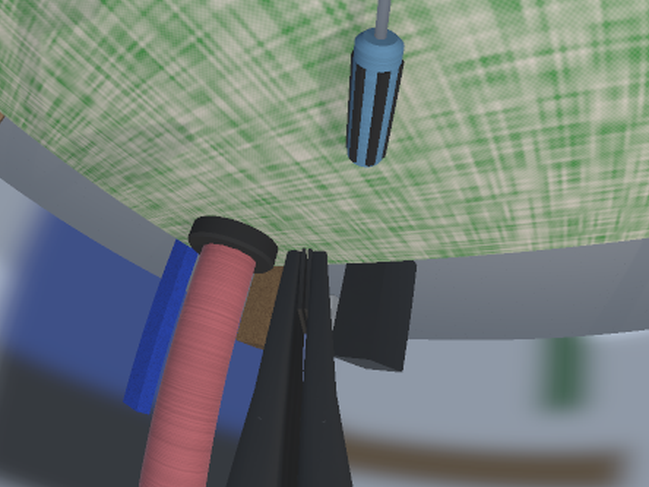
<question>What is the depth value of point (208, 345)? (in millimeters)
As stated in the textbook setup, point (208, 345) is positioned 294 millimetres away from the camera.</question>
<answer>294 mm</answer>
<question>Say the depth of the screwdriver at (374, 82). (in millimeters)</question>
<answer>approx. 131 mm</answer>
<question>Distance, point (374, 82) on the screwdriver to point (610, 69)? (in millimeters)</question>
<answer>approx. 105 mm</answer>
